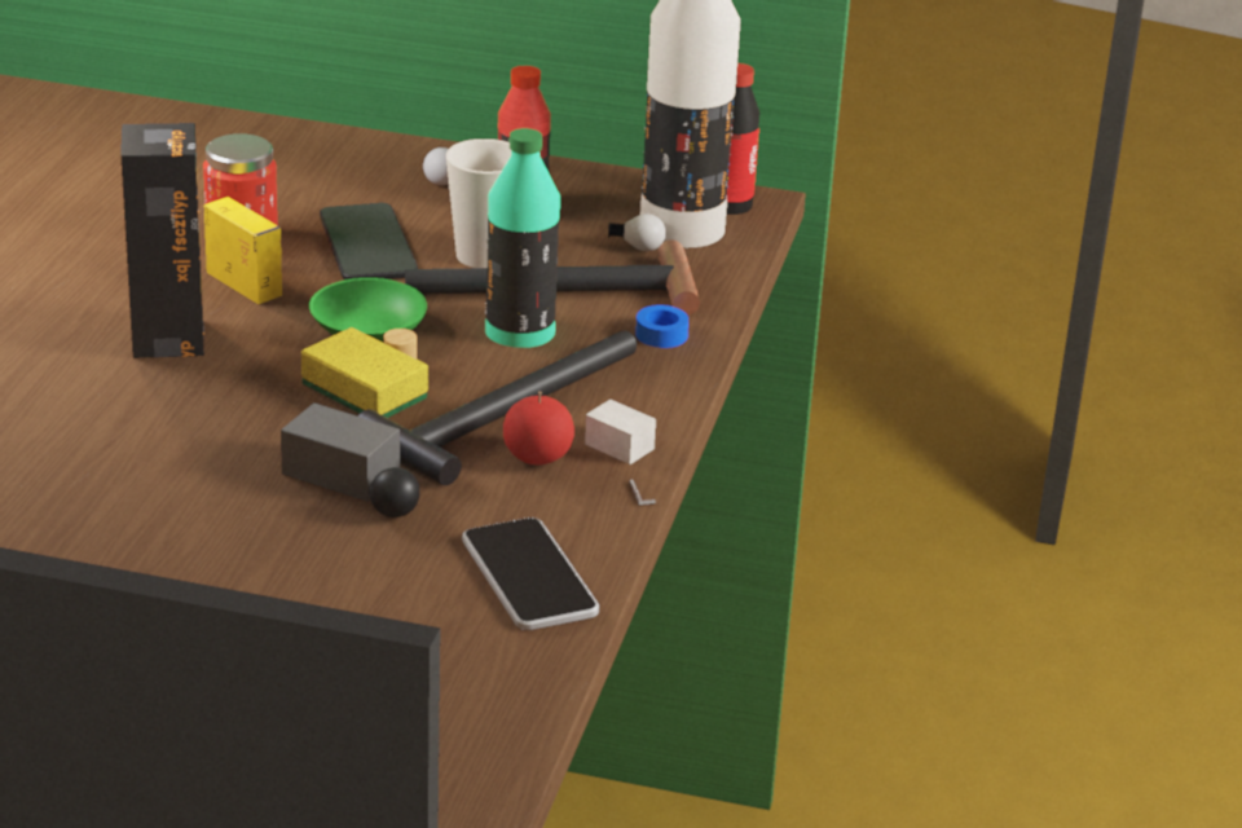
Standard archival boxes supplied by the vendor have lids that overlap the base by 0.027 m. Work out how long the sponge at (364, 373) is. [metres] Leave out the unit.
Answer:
0.11
